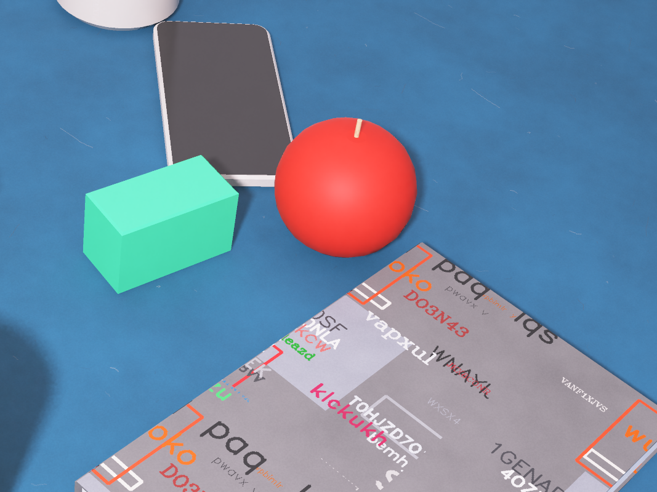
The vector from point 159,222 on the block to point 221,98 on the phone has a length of 153 mm.
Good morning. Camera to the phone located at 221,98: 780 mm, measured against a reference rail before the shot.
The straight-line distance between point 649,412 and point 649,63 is 324 mm.
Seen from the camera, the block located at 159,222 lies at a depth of 651 mm.
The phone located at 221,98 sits 780 mm from the camera.
